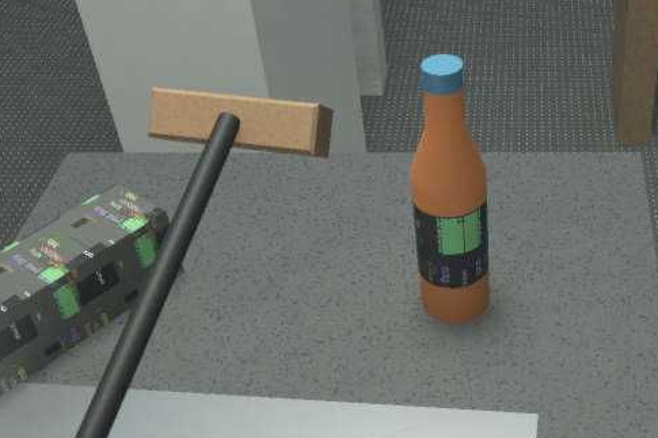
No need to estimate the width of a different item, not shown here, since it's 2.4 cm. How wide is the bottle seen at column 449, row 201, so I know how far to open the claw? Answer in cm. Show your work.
Depth ≈ 76.3 cm
Edges: (412, 189), (486, 187)
Apparent span = √((486 - 412)² + (189 - 187)²) = 74 px
Focal length ≈ 990 px
Actual span = depth · apparent span / focal length = 76.3 · 74 / 990 = 5.7 cm
